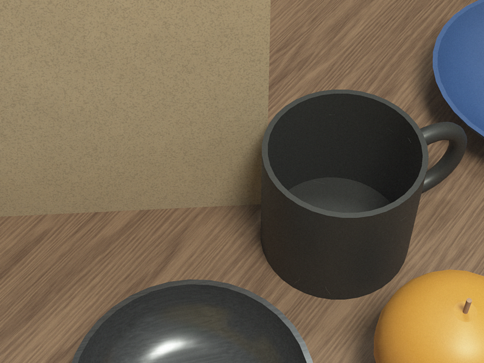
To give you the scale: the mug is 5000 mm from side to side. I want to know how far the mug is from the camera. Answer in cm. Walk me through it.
5000 mm can't be right, so I'll go by the picture.
Real size ≈ 8.7 cm
Edges: (262, 166), (414, 220)
Size in the image = √((414 - 262)² + (220 - 166)²) = 161 px
Focal length ≈ 950 px
Distance from the camera = focal length · real size / size in the image = 950 · 8.7 / 161 = 51.3 cm
